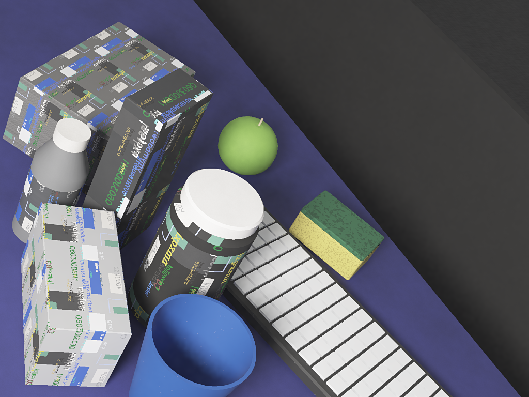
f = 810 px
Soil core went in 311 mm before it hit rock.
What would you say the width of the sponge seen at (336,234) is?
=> Probably around 91 mm.
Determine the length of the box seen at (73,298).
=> Around 151 mm, longest side.
